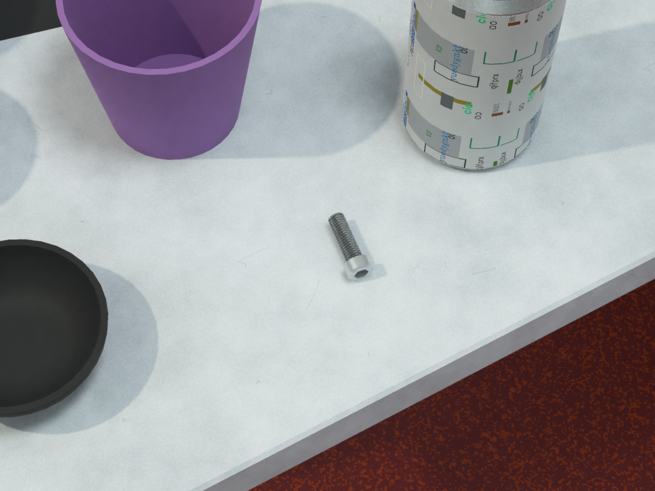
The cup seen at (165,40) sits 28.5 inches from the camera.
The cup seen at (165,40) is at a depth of 28.5 inches.
